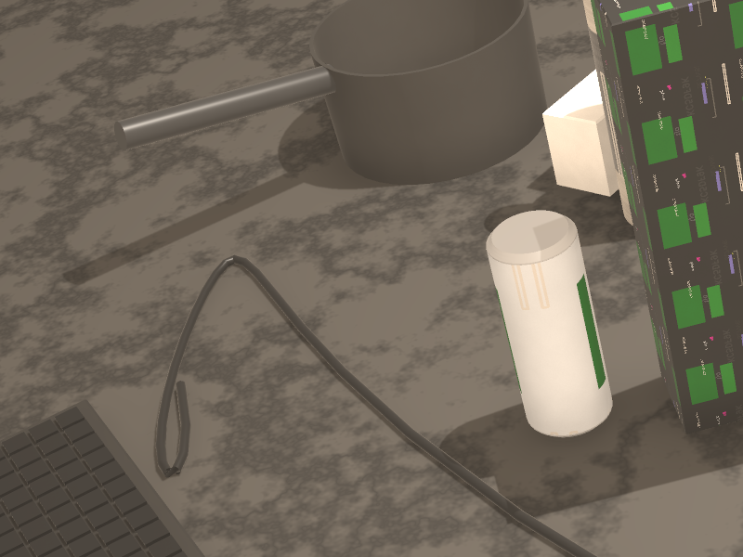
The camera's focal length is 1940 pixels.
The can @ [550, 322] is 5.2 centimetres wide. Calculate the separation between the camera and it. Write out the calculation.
Actual size = 5.2 cm (from the question)
Edges: (506, 333), (593, 314)
Size in pixels = √((593 − 506)² + (333 − 314)²) = 89 px
Distance from the camera = focal length × actual size ÷ size in pixels = 1940 × 5.2 ÷ 89 = 113.3 cm
